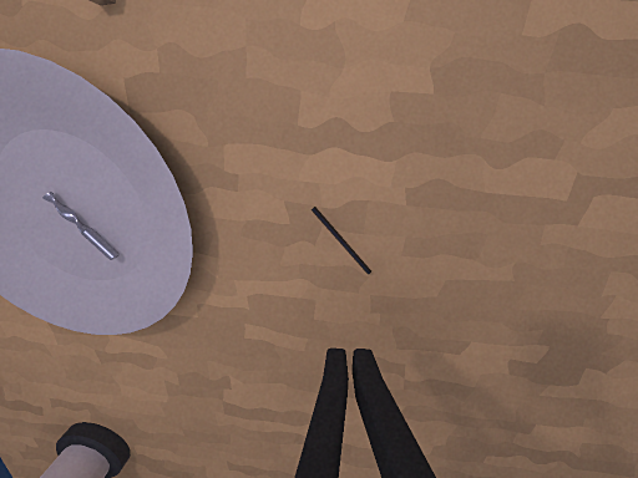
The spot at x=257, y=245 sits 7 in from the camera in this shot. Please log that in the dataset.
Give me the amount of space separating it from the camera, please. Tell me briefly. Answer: The camera sees the spot at x=257, y=245 at a depth of 7 in.
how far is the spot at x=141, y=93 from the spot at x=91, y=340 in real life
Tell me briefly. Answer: Going straight from the spot at x=91, y=340 to the spot at x=141, y=93 covers 7.8 in.
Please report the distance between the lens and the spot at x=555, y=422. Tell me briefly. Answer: Seen from the camera, the spot at x=555, y=422 lies at a depth of 8.2 in.
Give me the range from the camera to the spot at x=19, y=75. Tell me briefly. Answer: Seen from the camera, the spot at x=19, y=75 lies at a depth of 5.5 in.
